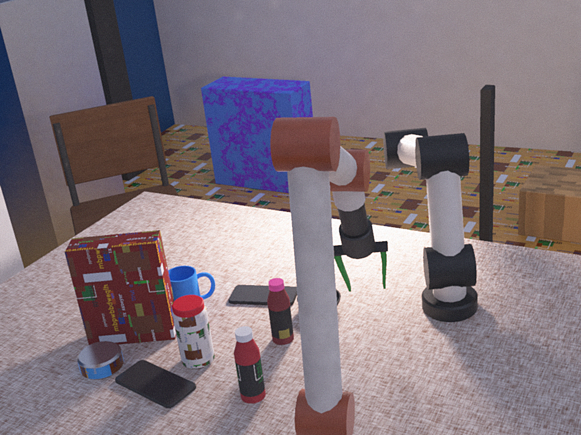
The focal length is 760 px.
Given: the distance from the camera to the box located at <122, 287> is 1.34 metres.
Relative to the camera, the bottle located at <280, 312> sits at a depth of 1.31 metres.
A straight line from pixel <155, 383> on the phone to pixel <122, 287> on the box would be 0.18 metres long.
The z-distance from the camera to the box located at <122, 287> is 1.34 metres.
